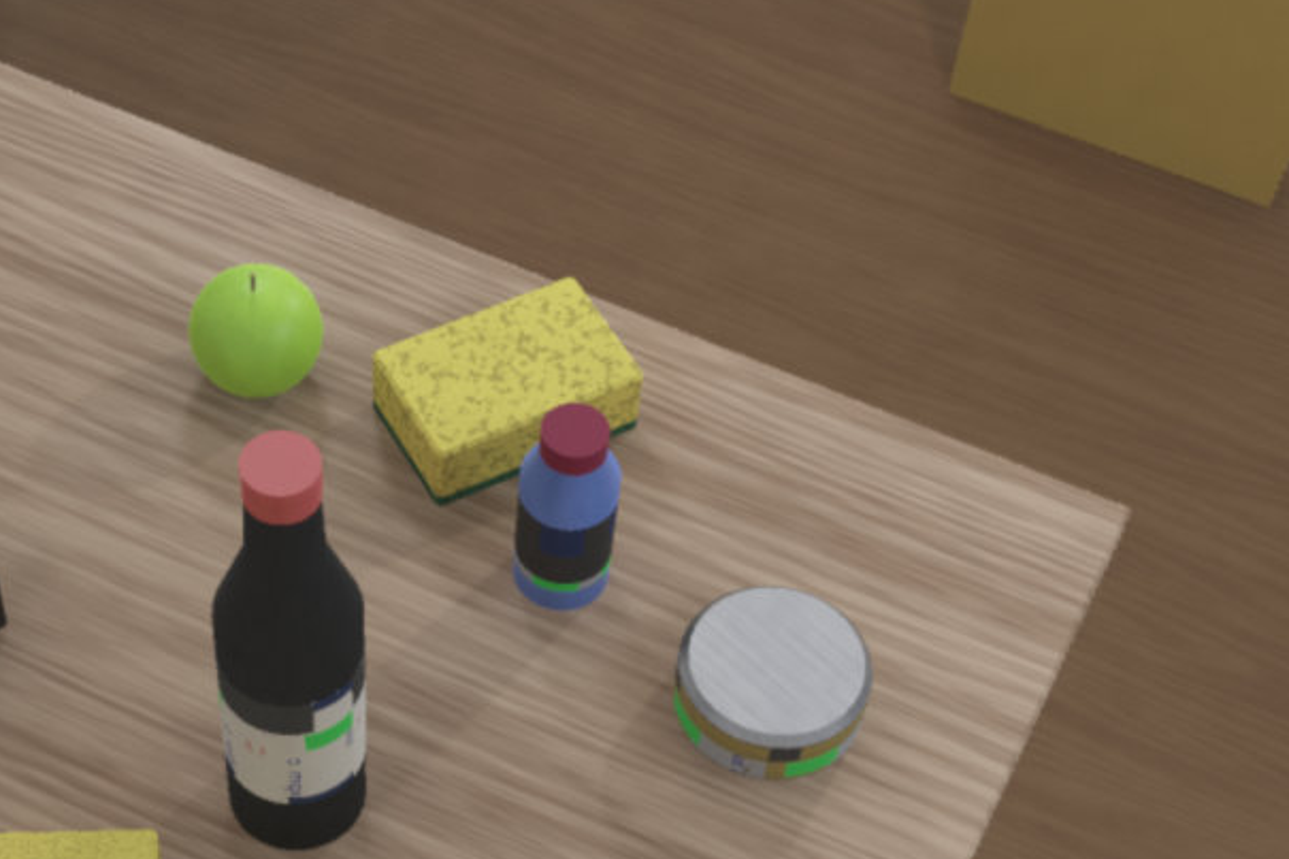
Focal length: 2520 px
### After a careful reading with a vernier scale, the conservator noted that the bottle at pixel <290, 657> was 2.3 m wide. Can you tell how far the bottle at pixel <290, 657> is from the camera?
around 37.9 inches

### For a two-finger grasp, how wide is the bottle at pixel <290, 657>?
I think there's been a mix-up: it looks like 2.3 inches, not 2.3 m.

